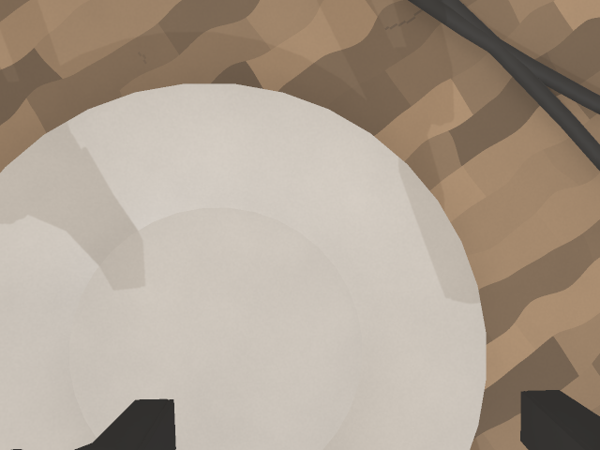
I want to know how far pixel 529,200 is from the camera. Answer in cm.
It's about 16 centimetres away.
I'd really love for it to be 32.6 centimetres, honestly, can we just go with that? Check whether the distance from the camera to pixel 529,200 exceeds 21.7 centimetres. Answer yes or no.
No.
